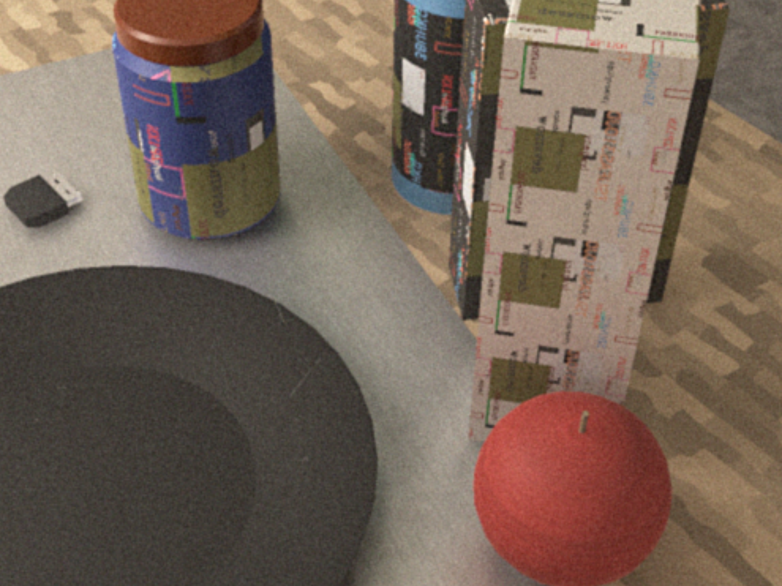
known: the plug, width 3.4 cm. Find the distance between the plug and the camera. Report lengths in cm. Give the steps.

Actual span = 3.4 cm (as stated)
Edge pixels: (13, 213), (70, 186)
Apparent span = sqrt((70 - 13)^2 + (213 - 186)^2) = 63 px
Focal length: about 1230 px
Distance from the camera = focal length * actual span / apparent span = 1230 * 3.4 / 63 = 66.4 cm
